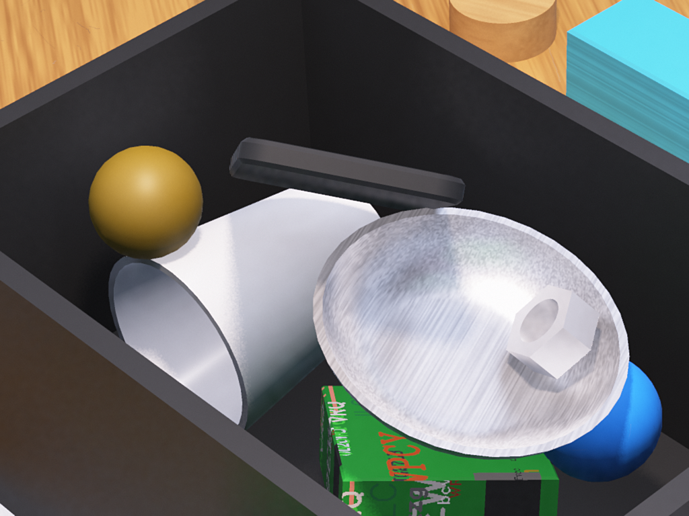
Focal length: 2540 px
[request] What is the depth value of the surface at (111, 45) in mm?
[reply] 1139
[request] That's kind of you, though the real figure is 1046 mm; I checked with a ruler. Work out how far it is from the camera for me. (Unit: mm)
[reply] 1046
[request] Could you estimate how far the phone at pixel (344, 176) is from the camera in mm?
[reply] 703
